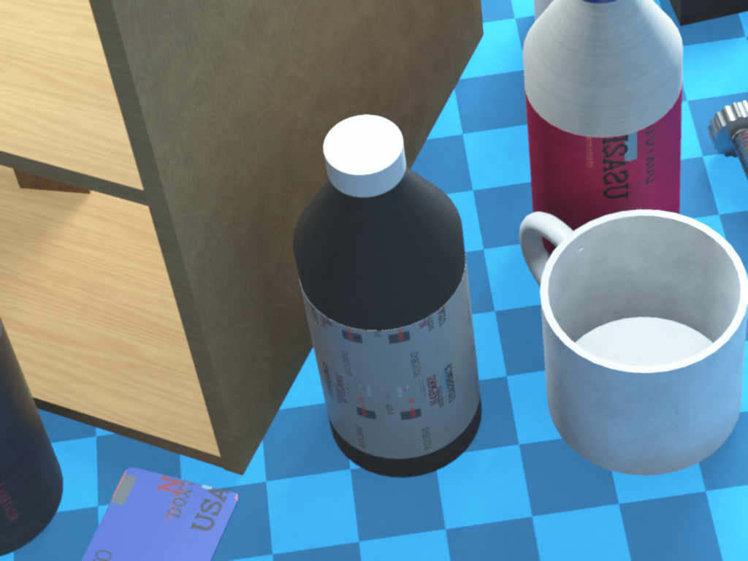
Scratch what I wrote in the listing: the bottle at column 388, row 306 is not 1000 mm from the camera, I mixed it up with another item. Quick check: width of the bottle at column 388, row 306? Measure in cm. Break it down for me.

Distance: about 82.9 cm
Edge pixels: (305, 305), (468, 286)
Apparent size = sqrt((468 - 305)^2 + (305 - 286)^2) = 164 px
Focal length: about 2070 px
Physical size = distance * apparent size / focal length = 82.9 * 164 / 2070 = 6.6 cm
